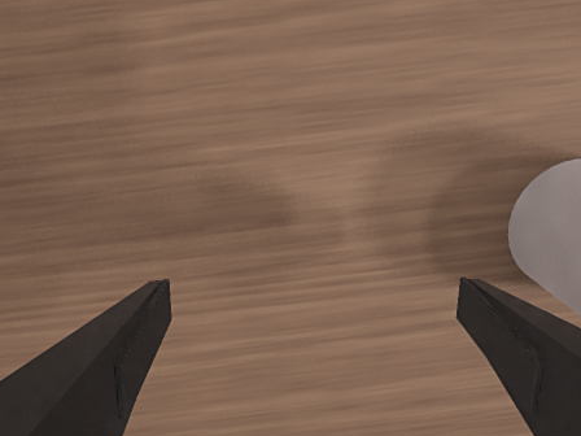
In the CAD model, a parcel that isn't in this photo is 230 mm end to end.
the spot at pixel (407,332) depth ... 194 mm
